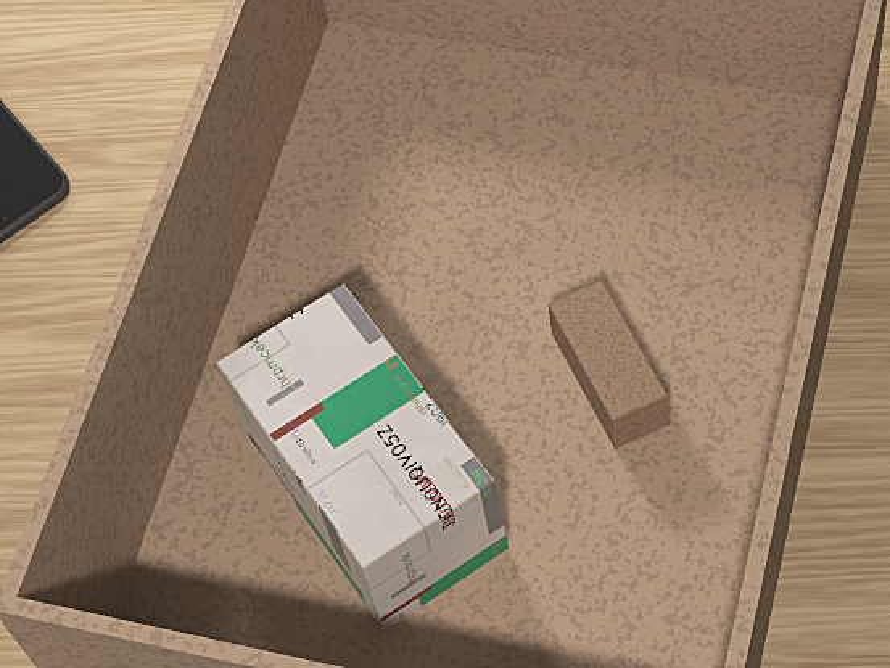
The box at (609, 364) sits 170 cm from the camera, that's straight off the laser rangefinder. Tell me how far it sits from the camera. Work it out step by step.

Depth = 170.0 cm (given)
So the depth is 170.0 cm.
